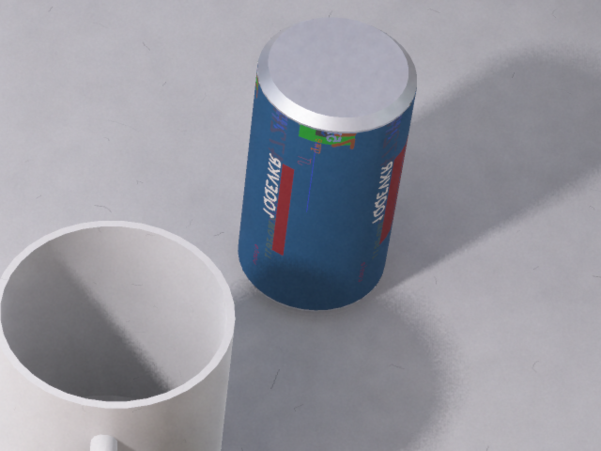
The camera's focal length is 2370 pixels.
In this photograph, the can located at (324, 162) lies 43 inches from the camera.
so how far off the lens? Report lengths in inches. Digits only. 43
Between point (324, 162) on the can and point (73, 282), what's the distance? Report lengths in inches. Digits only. 5.1
